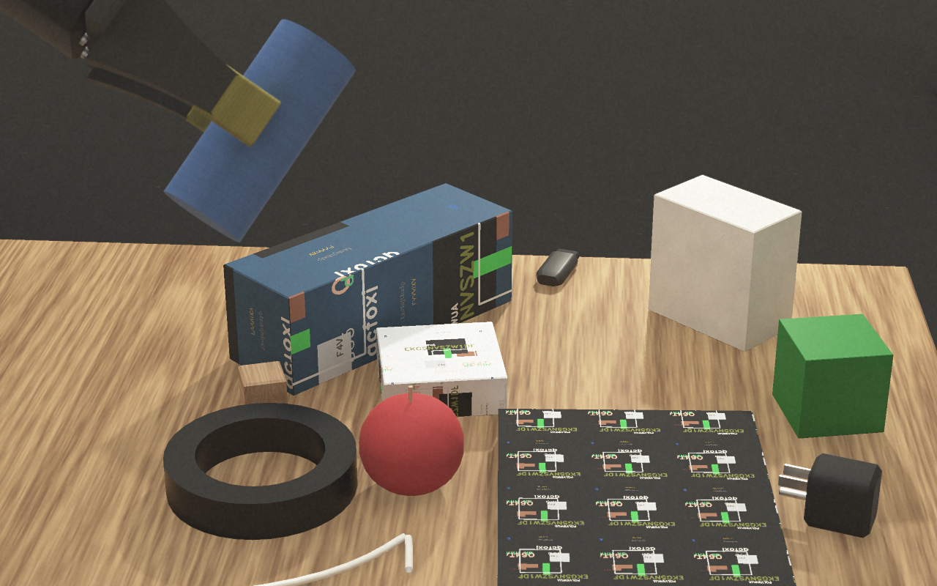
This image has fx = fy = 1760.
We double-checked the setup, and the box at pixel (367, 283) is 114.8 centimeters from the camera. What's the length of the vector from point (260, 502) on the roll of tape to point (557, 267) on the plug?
Roughly 37.6 centimeters
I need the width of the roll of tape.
Roughly 11 centimeters
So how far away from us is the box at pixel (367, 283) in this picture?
114.8 centimeters
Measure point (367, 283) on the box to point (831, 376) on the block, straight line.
Roughly 30.3 centimeters
